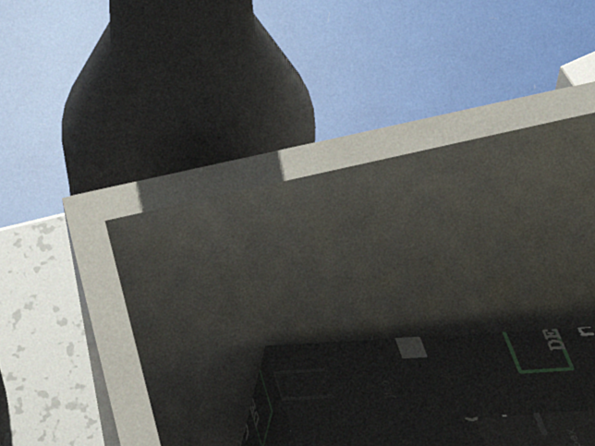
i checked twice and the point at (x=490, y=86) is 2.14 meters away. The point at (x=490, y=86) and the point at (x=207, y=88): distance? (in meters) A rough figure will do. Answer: About 1.56 meters.
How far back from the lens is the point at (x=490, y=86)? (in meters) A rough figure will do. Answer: 2.14 meters.
